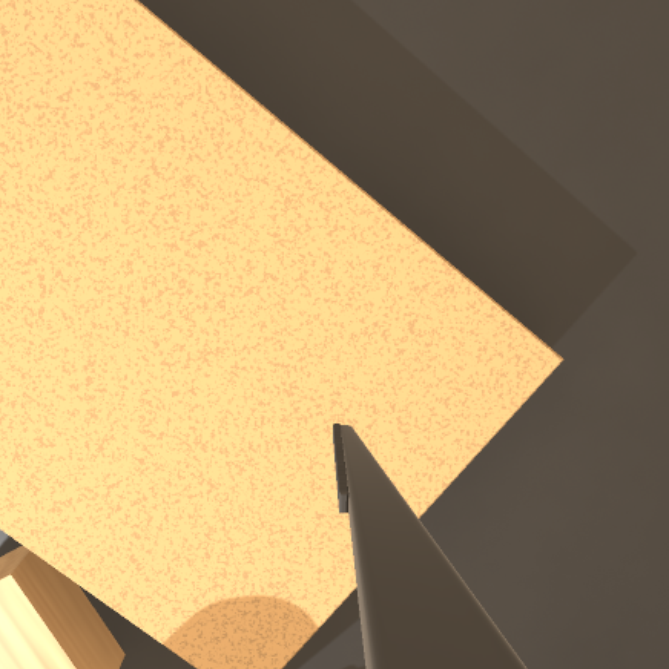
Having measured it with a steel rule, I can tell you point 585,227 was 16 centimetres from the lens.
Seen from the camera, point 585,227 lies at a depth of 16 centimetres.
